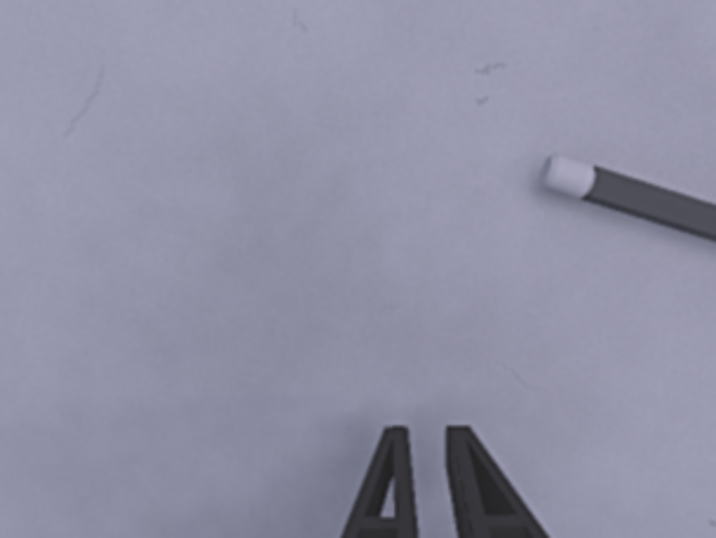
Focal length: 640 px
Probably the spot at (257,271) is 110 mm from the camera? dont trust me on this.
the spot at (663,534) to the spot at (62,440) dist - 149 mm
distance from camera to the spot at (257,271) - 138 mm
